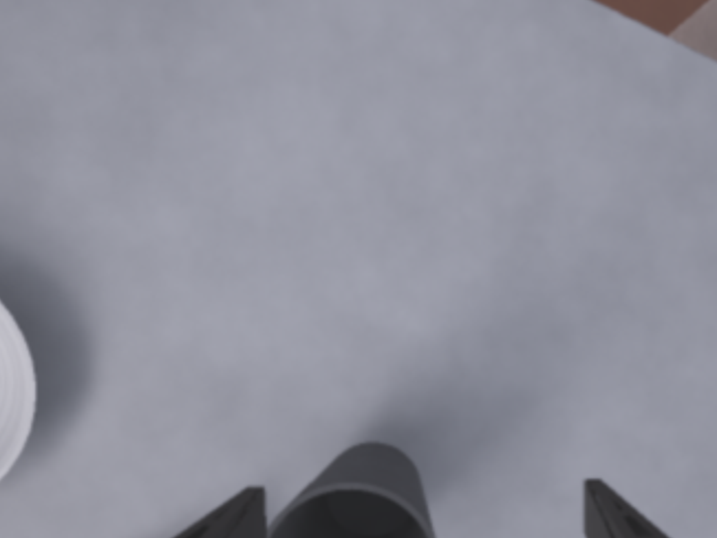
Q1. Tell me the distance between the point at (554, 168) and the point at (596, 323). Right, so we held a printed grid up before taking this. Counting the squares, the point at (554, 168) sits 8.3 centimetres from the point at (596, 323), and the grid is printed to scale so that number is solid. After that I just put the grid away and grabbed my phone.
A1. 8.3 centimetres.

